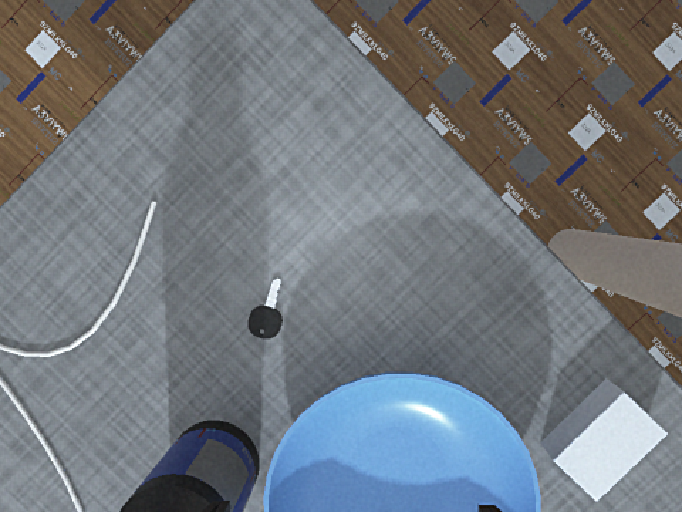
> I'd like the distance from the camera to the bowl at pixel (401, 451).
0.398 m.
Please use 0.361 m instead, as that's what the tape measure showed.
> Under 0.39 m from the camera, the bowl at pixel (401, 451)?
Yes.
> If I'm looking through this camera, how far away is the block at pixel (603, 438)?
0.331 m.
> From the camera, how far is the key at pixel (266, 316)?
0.358 m.
